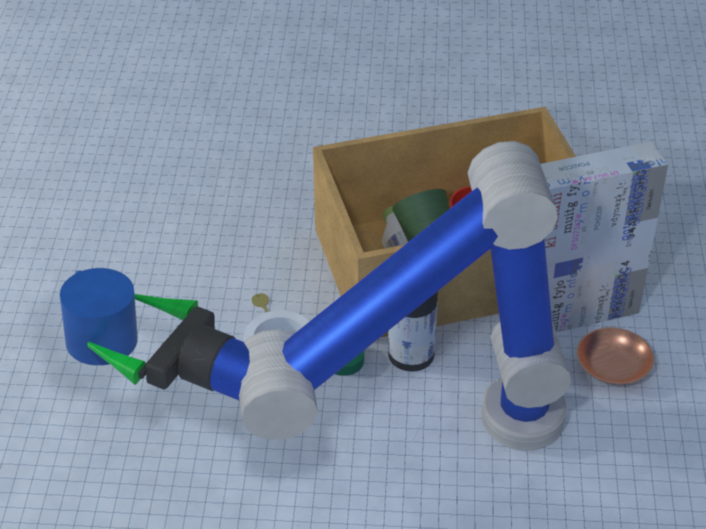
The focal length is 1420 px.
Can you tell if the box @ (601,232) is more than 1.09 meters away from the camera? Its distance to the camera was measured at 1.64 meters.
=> yep
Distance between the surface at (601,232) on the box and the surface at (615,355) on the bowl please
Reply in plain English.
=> The segment joining the surface at (601,232) on the box and the surface at (615,355) on the bowl has a length of 0.16 meters.
